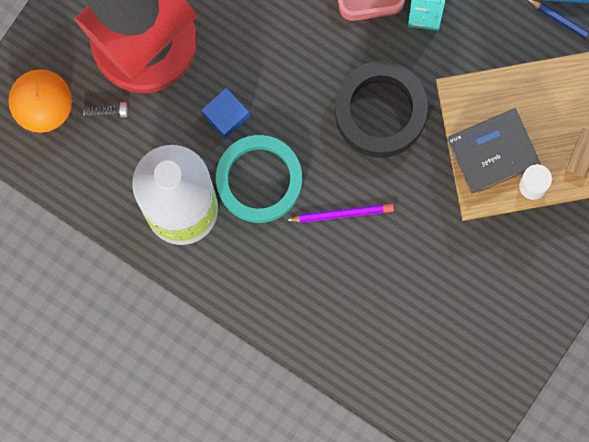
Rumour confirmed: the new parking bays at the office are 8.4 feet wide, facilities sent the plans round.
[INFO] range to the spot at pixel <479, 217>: 10.9 feet
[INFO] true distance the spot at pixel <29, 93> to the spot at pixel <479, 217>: 1.8 feet
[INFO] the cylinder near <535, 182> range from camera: 10.7 feet
